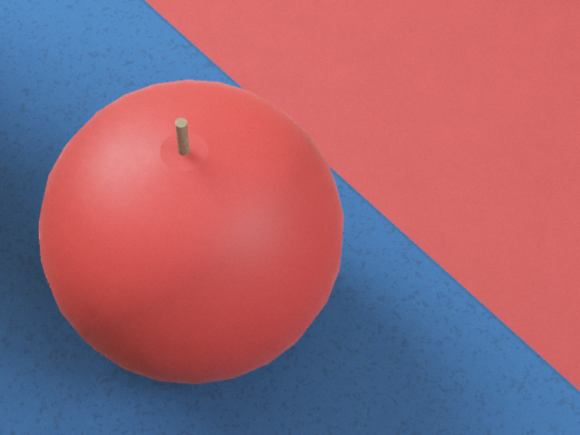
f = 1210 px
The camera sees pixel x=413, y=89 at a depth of 1472 millimetres.
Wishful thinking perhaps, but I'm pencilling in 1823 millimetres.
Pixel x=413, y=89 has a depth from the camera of 1472 millimetres.
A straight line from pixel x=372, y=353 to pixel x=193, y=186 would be 78 millimetres long.
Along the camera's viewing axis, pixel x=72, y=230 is 260 millimetres out.
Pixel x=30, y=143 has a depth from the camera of 340 millimetres.
